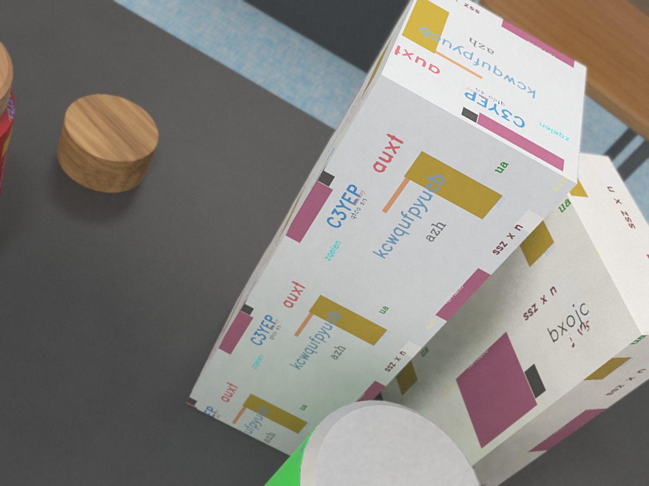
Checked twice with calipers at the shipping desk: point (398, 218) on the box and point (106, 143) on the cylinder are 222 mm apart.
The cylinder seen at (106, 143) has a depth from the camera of 437 mm.
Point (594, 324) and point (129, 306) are 229 mm apart.
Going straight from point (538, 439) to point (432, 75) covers 190 mm.
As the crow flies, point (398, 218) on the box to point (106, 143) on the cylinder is 222 mm.
